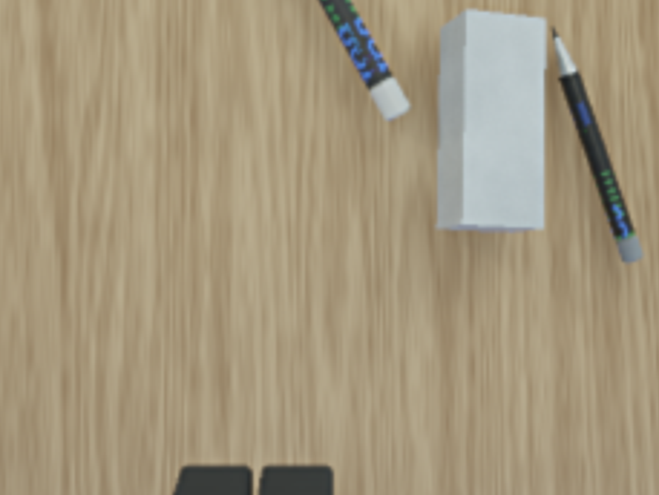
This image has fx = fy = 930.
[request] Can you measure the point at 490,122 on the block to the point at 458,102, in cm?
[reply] 1.4
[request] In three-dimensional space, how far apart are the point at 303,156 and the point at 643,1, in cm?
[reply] 16.5
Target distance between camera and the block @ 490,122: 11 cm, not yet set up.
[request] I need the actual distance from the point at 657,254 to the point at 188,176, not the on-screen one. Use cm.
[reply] 19.7
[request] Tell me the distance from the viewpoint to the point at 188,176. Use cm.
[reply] 34.2
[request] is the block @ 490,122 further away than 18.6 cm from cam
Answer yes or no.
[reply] yes
